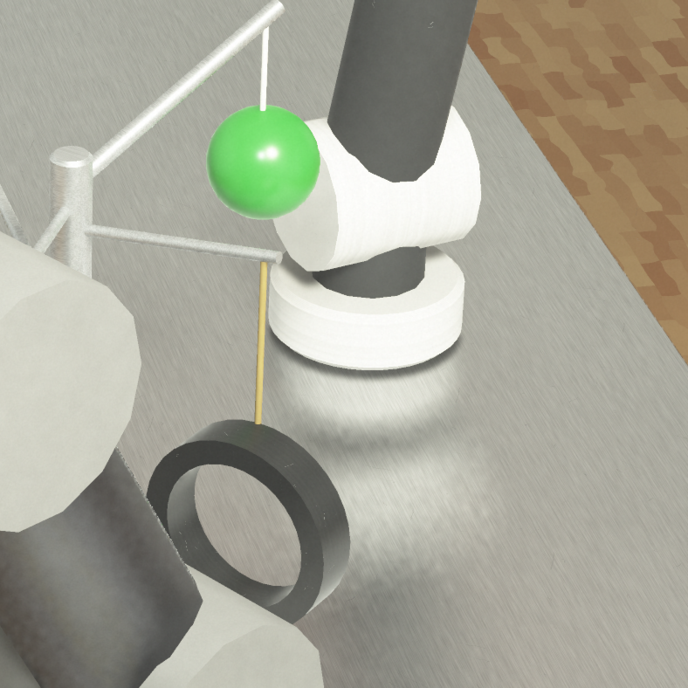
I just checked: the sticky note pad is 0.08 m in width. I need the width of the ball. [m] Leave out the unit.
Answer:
0.06
